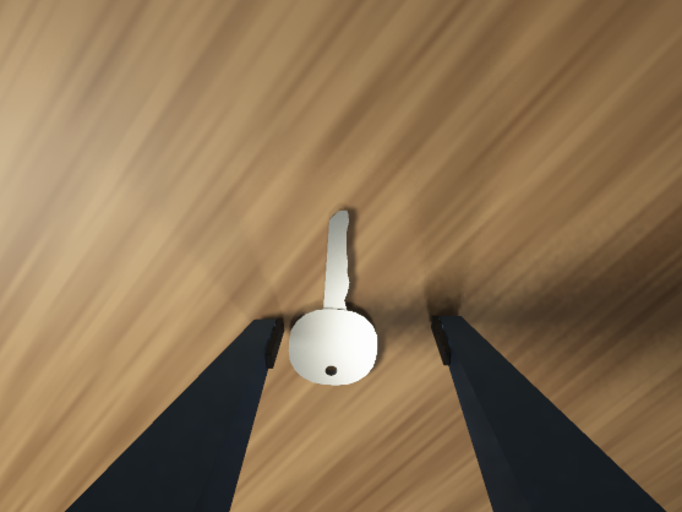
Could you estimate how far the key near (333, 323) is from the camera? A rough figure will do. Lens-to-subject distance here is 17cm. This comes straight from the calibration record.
Depth: 17cm.
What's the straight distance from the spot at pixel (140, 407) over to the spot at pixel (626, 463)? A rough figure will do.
I get 24cm.
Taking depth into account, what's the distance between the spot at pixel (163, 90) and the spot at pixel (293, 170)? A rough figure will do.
5cm
